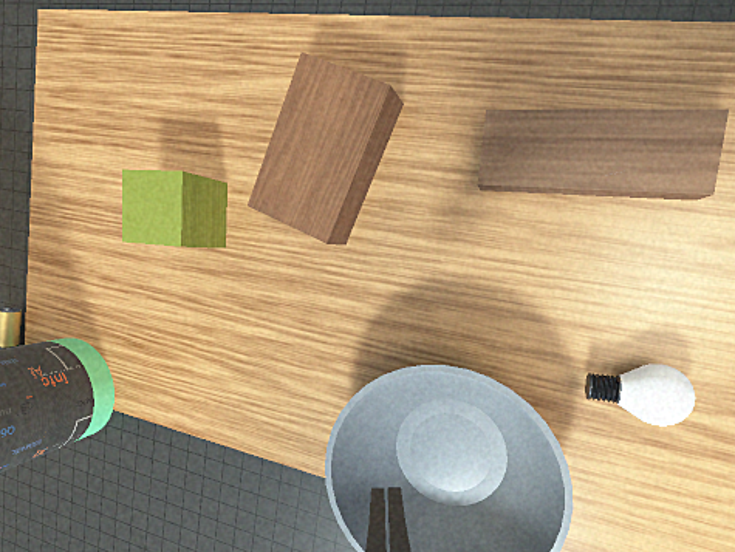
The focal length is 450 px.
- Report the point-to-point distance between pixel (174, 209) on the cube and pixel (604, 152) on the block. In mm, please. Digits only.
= 195
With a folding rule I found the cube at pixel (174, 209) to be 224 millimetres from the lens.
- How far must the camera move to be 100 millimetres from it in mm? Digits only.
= 124
